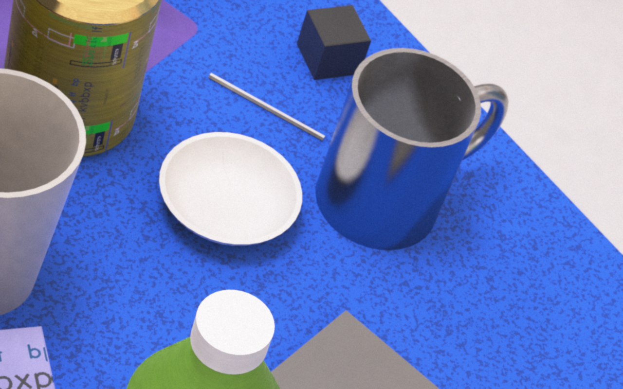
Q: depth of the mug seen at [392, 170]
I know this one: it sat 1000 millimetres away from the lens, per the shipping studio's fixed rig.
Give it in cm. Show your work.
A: Depth = 100.0 cm, as given
No estimate is needed, so the answer is 100.0 cm.
